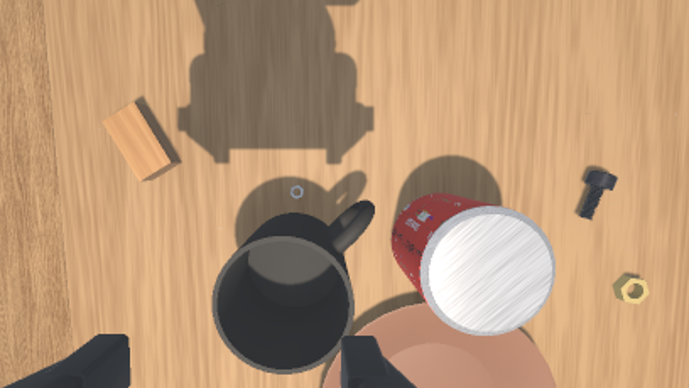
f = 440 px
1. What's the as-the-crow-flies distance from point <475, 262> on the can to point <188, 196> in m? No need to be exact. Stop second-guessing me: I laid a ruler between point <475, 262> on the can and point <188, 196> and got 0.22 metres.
0.22 metres
